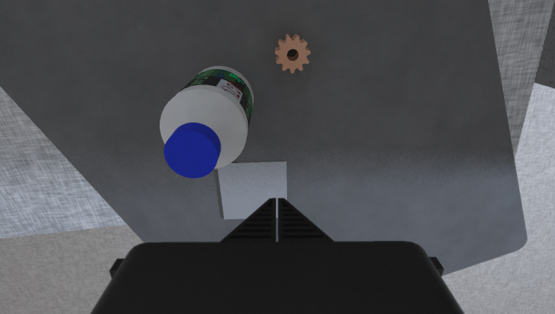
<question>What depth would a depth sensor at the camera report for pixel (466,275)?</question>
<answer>1603 millimetres from the camera.</answer>
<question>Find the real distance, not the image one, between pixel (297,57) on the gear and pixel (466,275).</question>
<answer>Around 1817 millimetres, point to point.</answer>
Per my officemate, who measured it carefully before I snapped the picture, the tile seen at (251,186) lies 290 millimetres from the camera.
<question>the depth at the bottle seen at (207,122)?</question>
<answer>The camera is 166 millimetres from the bottle seen at (207,122).</answer>
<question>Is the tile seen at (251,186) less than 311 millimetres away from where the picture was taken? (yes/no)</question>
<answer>Yes.</answer>
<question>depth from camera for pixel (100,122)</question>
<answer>The depth is 262 millimetres.</answer>
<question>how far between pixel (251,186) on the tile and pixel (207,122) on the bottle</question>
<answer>Straight line: 133 millimetres.</answer>
